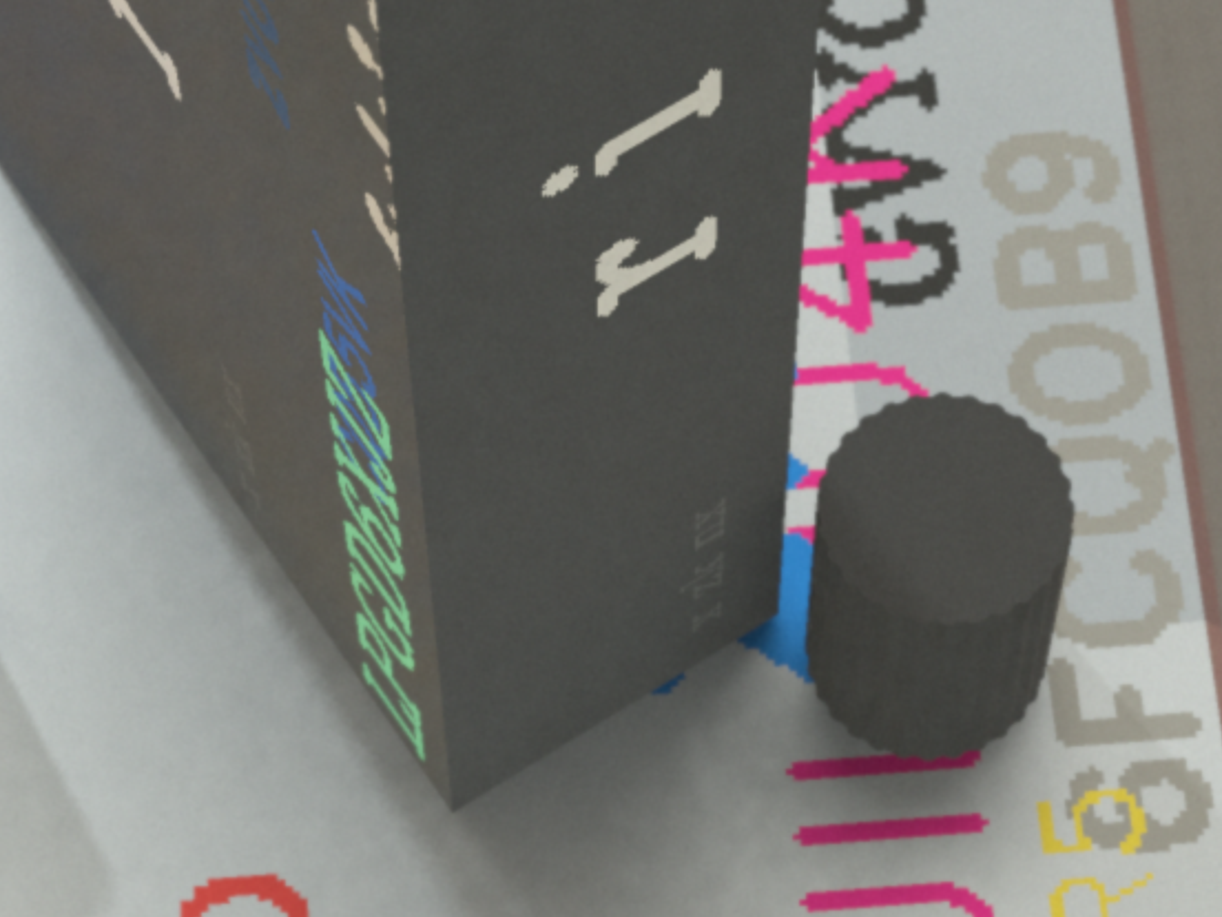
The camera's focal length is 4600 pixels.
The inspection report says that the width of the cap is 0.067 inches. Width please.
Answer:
0.067 inches can't be right. It looks like about 0.9 inches.
